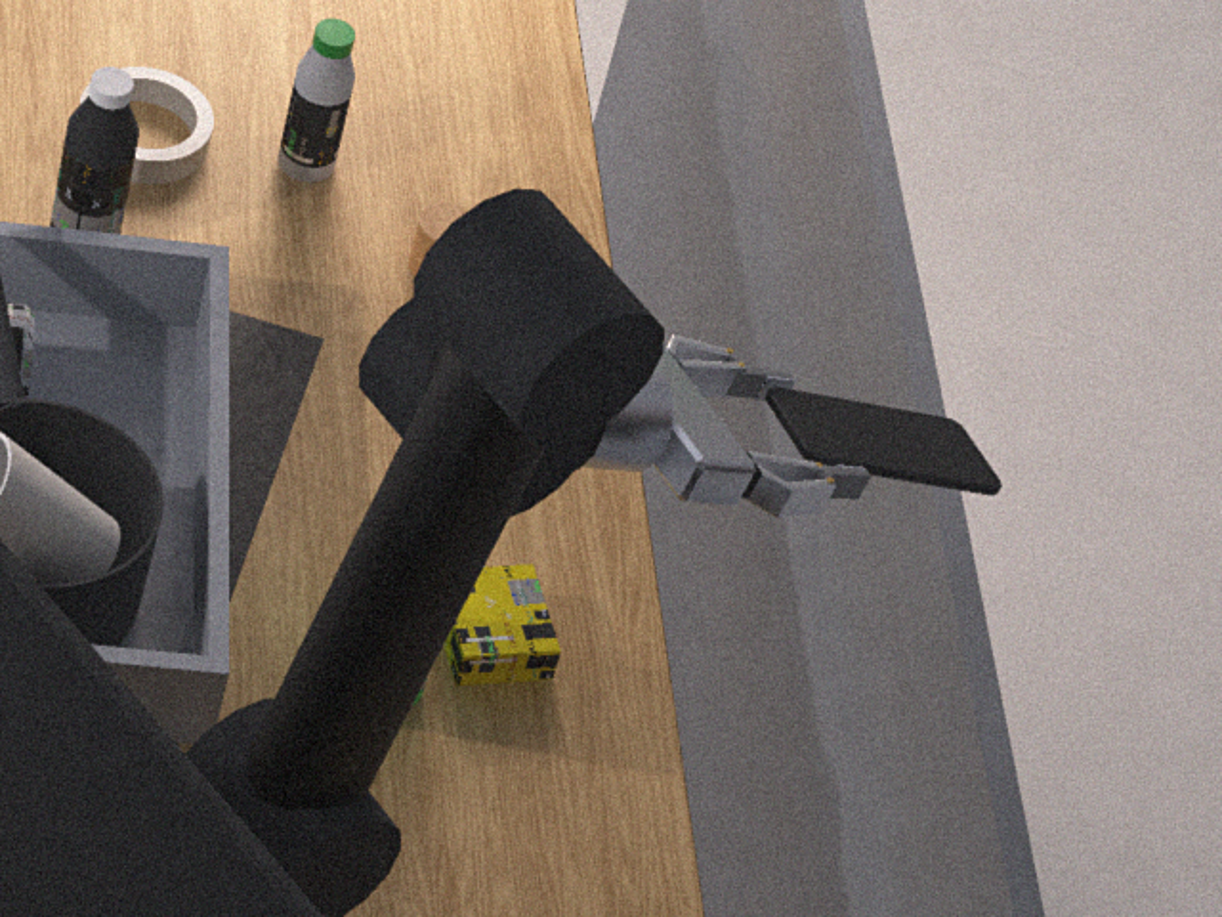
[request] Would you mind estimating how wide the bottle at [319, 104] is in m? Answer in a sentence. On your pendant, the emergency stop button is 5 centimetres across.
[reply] In reality, the bottle at [319, 104] is 0.04 m wide.
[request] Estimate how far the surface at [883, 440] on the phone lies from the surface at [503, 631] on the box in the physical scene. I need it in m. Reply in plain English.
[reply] Straight-line distance, the surface at [503, 631] on the box to the surface at [883, 440] on the phone: 0.37 m.
